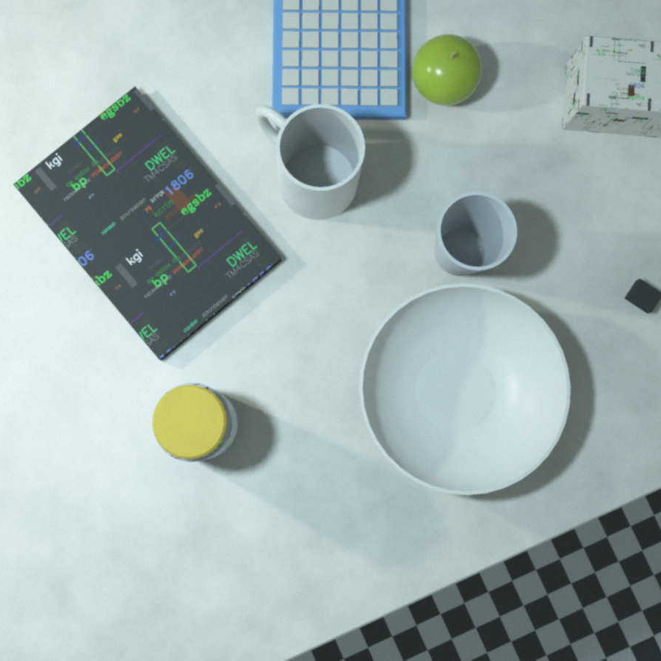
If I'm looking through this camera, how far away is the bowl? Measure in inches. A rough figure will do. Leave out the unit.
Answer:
36
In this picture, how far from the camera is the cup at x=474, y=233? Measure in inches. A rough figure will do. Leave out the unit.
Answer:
37
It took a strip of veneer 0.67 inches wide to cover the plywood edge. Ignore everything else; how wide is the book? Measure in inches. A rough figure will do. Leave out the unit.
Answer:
6
